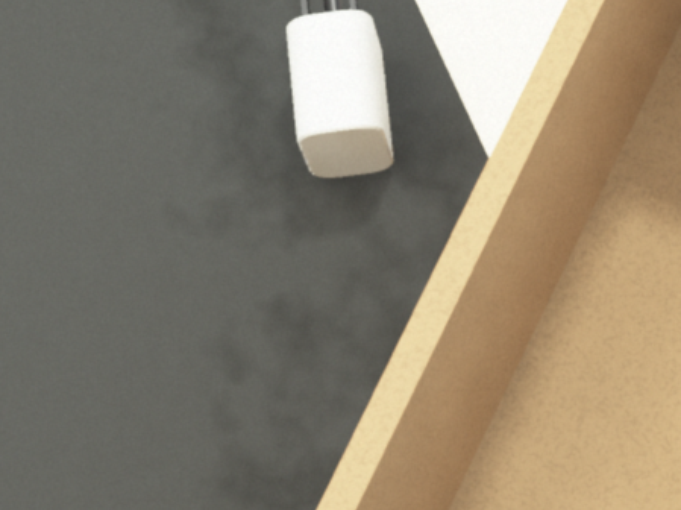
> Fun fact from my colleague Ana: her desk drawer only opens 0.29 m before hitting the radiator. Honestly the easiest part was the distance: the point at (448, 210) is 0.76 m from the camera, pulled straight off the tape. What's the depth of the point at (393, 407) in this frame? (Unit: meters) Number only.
0.619
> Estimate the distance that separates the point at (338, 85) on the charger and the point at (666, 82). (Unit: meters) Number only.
0.094
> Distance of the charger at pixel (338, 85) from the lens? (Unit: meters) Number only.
0.732
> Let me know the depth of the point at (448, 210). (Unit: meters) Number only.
0.76
